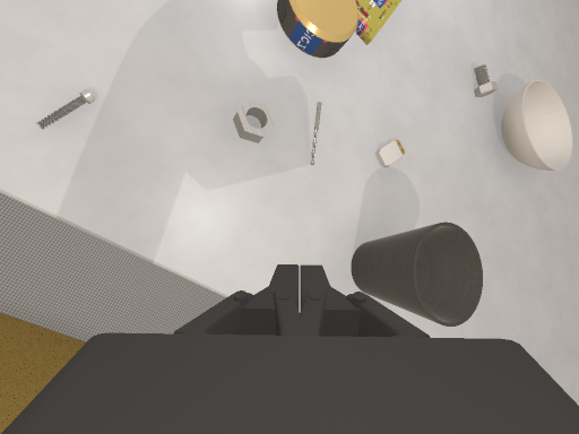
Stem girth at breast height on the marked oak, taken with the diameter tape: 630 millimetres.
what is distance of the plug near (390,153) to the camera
335 millimetres
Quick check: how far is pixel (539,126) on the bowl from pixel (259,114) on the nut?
497 millimetres
